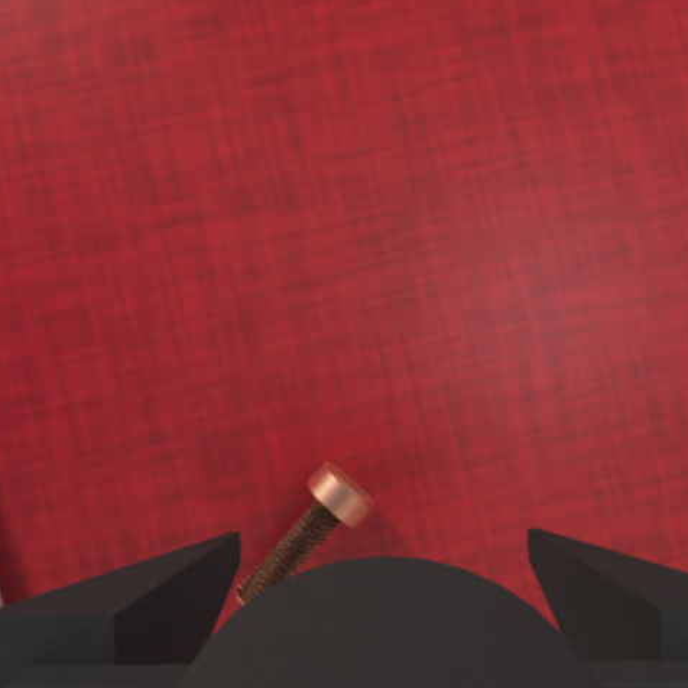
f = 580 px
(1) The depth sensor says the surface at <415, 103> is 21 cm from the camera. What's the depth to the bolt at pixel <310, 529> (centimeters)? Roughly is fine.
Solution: 18 cm
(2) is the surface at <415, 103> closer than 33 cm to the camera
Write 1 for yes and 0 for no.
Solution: 1
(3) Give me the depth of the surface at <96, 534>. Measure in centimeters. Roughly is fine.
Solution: 20 cm
